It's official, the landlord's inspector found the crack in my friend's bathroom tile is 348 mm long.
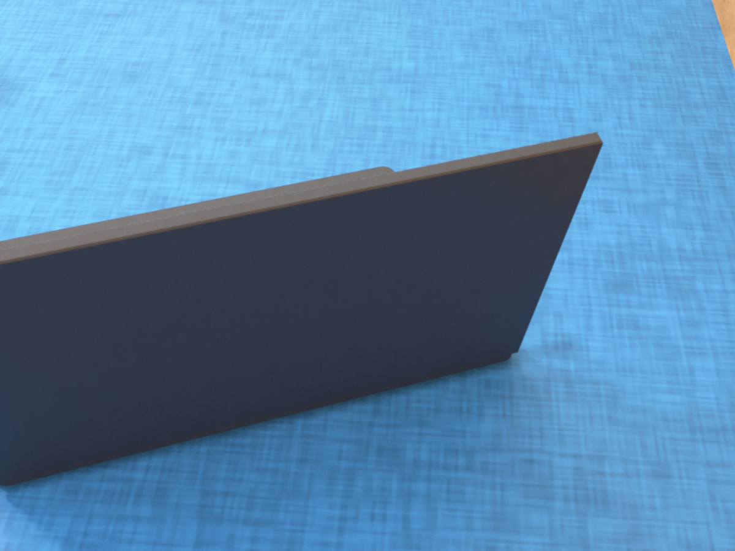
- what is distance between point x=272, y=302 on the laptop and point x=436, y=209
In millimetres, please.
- 102 mm
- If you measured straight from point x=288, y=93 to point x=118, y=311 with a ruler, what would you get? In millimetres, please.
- 500 mm
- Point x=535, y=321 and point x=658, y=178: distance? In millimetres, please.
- 213 mm
